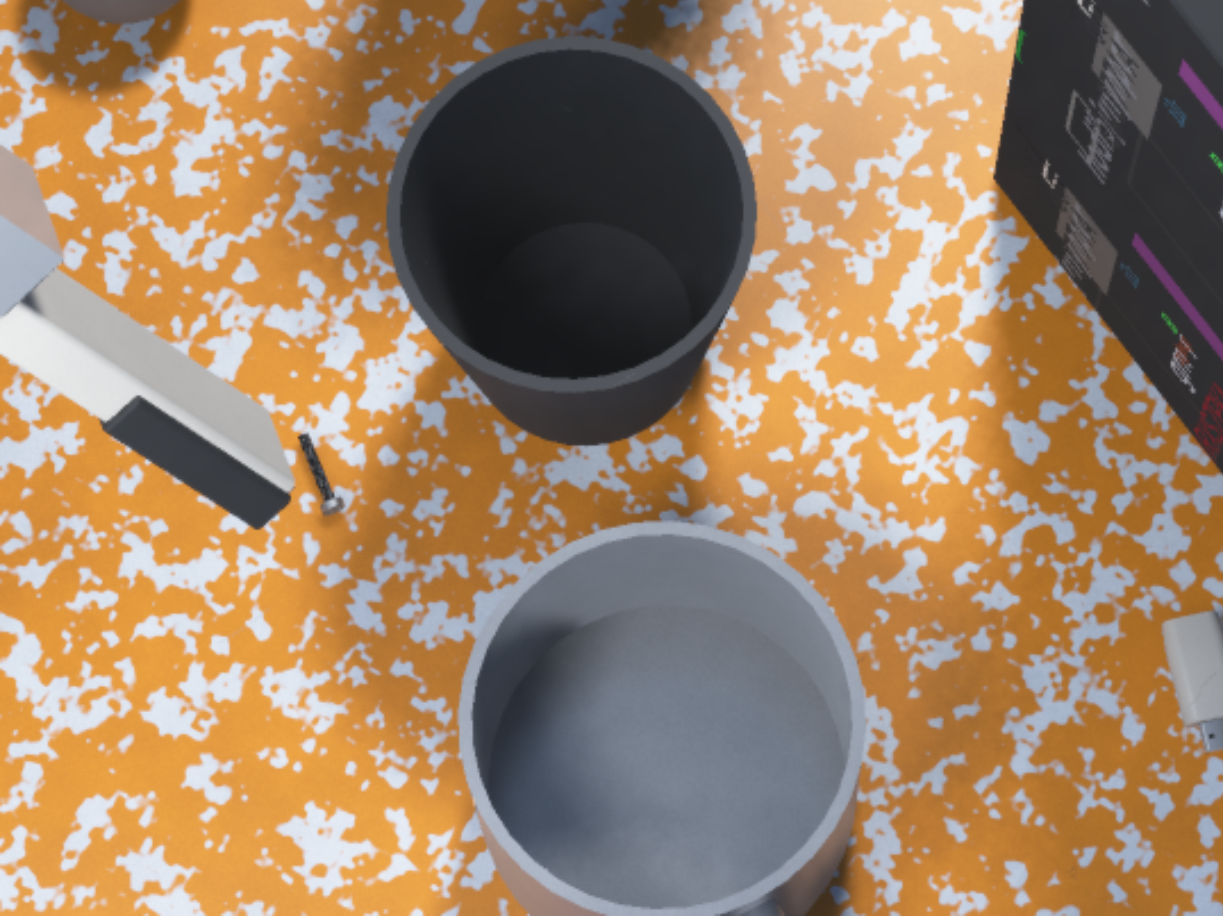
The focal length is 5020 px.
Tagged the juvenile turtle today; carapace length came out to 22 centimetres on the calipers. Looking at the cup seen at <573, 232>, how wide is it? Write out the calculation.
Distance from the camera ≈ 110.6 cm
Endpoints: (441, 90), (705, 353)
Apparent size = sqrt((705 - 441)^2 + (353 - 90)^2) = 373 px
Actual size = distance from the camera * apparent size / focal length = 110.6 * 373 / 5020 = 8.2 cm
